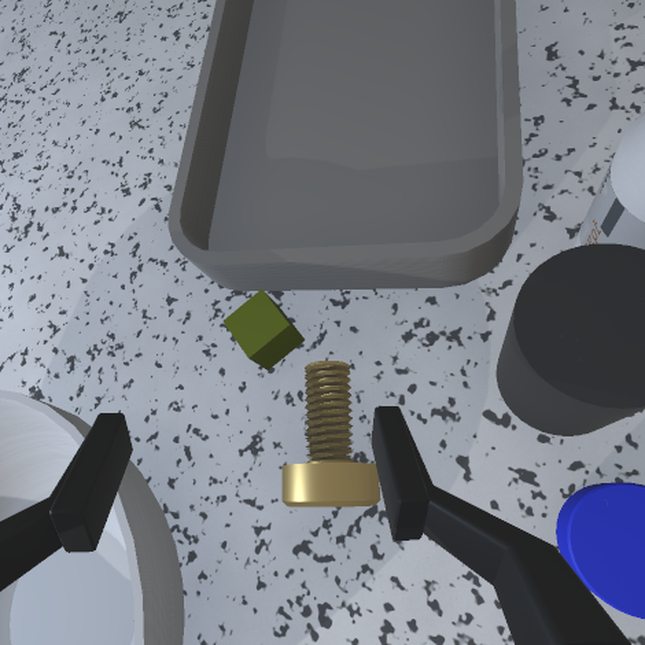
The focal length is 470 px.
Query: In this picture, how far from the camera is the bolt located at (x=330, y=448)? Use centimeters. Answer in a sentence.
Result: The bolt located at (x=330, y=448) sits about 18.3 centimeters away.
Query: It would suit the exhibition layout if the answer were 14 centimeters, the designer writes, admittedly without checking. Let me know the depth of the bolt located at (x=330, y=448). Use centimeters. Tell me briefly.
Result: Somewhere near 18.3 centimeters.
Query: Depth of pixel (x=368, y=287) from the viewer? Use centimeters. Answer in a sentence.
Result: It's about 22.5 centimeters away.
